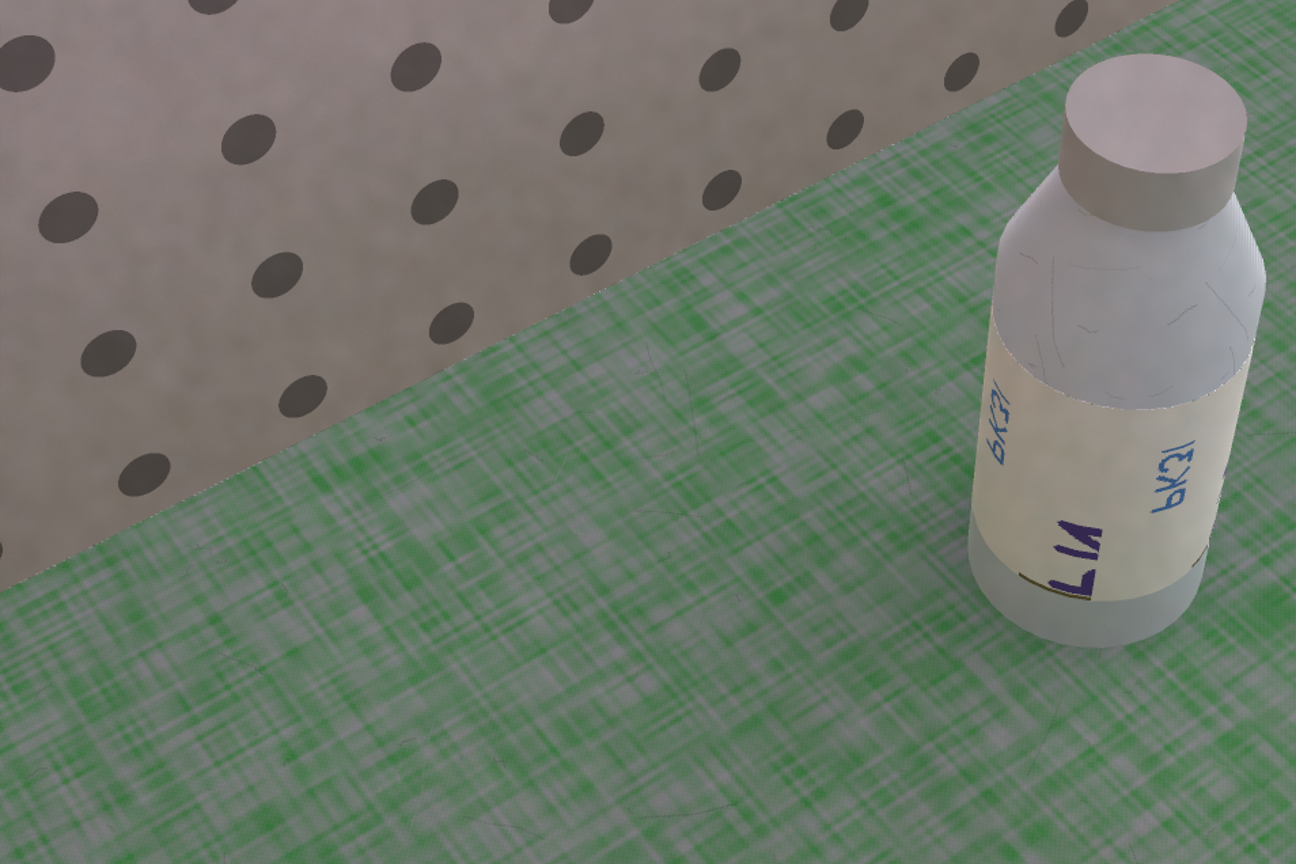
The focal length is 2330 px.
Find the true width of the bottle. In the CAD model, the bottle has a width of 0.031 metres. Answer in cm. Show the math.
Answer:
True size ~ 3.1 cm (from the question)
No estimate is needed, so the answer is 3.1 cm.
